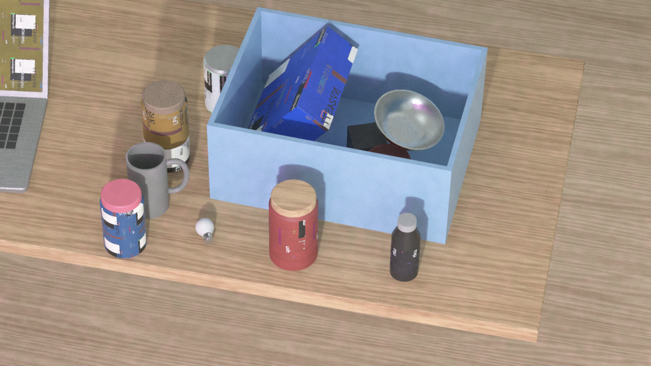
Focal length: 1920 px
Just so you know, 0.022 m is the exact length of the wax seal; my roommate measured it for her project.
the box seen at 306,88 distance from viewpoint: 3.13 m
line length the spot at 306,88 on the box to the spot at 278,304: 0.98 m
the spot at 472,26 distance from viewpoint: 4.64 m
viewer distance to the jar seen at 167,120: 3.15 m
